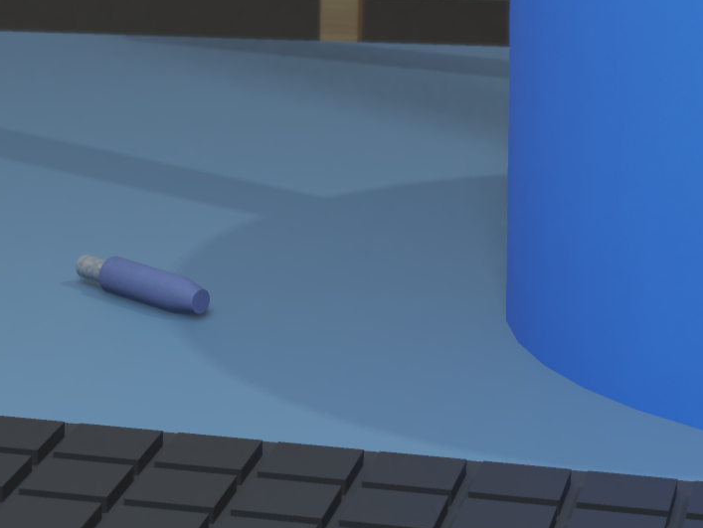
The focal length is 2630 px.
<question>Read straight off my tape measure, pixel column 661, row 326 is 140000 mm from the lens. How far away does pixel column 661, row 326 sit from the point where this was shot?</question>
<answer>140000 mm can't be right. It looks like about 545 mm.</answer>
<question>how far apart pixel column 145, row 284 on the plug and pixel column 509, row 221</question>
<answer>approximately 86 mm</answer>
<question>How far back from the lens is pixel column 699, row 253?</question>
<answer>approximately 534 mm</answer>
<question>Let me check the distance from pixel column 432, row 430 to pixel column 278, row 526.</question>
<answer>approximately 103 mm</answer>
